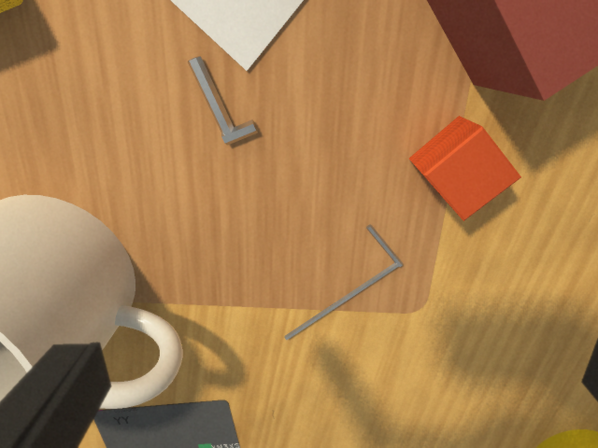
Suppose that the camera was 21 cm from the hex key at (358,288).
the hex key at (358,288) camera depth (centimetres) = 21
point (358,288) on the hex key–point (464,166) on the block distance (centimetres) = 8.4
